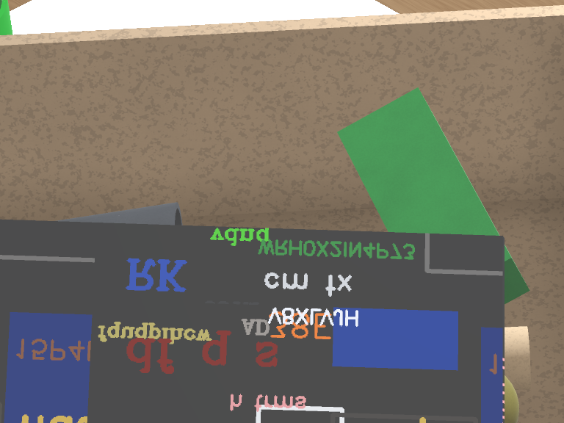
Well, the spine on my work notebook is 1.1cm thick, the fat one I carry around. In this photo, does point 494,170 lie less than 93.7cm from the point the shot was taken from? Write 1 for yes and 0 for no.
0
